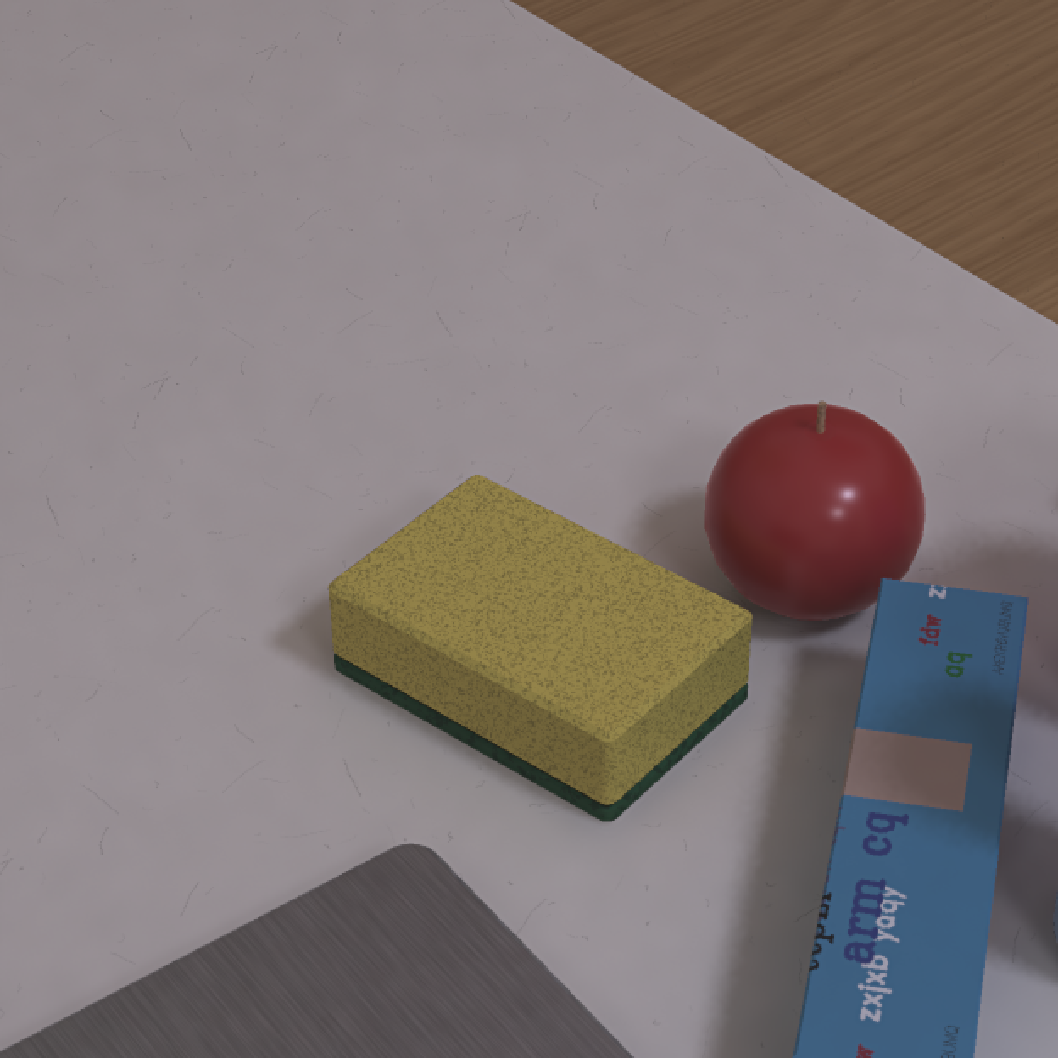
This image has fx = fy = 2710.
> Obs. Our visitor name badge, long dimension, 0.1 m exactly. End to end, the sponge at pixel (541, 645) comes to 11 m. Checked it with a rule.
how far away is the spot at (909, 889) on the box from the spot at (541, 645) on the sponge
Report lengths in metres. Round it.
Around 0.14 m.
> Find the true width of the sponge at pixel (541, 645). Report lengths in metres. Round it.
Around 0.08 m.
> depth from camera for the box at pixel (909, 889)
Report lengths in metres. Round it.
Around 0.69 m.
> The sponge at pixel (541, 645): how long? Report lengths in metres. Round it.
Roughly 0.11 m. The 11 m figure must have the wrong number or unit.
